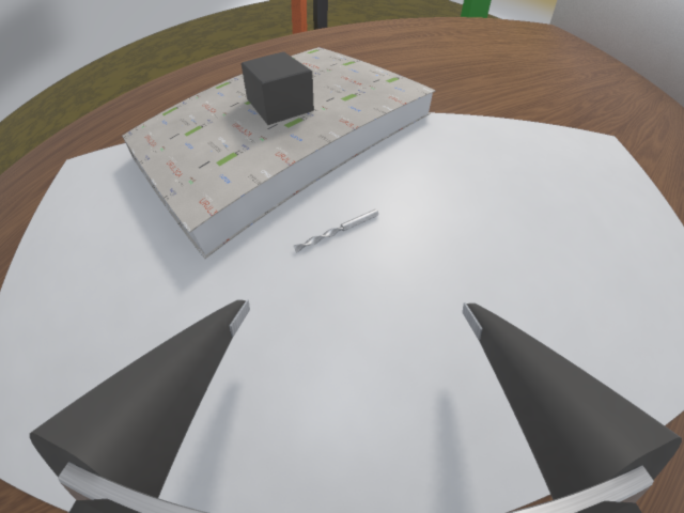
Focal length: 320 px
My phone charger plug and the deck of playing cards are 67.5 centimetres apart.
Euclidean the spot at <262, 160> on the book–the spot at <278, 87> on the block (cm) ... 5.8
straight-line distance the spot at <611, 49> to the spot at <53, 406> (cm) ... 148
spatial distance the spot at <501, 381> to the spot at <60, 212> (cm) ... 35.4
